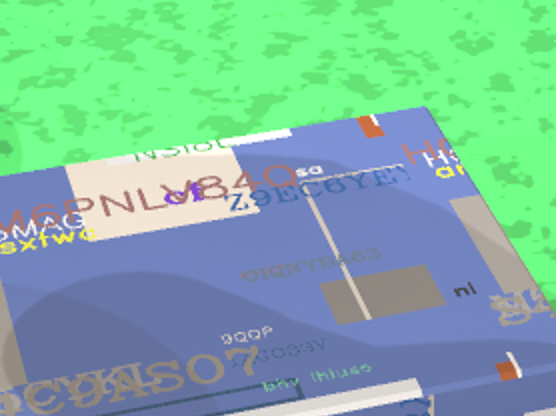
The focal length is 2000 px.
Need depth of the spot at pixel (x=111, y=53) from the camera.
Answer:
Roughly 0.419 meters from the viewpoint.
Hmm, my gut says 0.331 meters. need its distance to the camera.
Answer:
It's roughly 0.419 meters from the lens.
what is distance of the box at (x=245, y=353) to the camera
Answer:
Close to 0.292 meters.
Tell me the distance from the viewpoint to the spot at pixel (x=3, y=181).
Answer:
About 0.332 meters from the camera.
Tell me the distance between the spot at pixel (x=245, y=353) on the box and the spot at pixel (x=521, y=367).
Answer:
approx 0.04 meters
